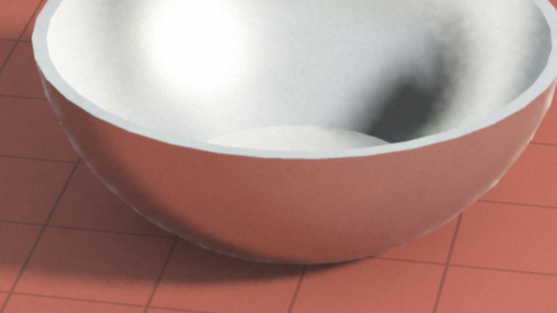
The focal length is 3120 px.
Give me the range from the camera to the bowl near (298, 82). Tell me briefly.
The camera is separated from the bowl near (298, 82) by 67.8 centimetres.
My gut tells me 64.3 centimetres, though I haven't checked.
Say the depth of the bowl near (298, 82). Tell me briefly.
The bowl near (298, 82) has a depth from the camera of 67.8 centimetres.
